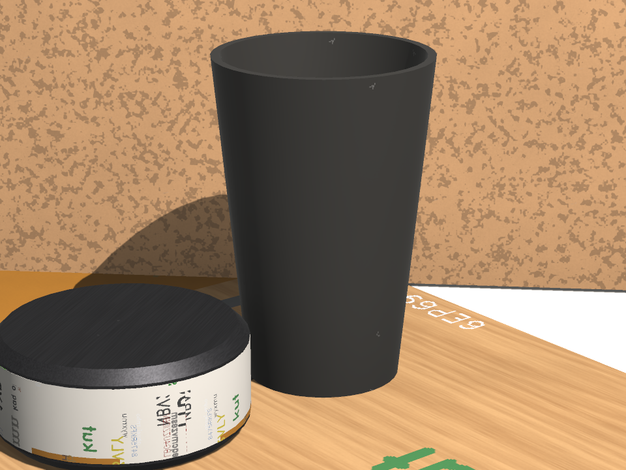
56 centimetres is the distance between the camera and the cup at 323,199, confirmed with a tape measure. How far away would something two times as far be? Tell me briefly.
It works out to 112 centimetres.
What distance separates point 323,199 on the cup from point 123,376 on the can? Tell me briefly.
Between point 323,199 on the cup and point 123,376 on the can, the distance is 9 centimetres.
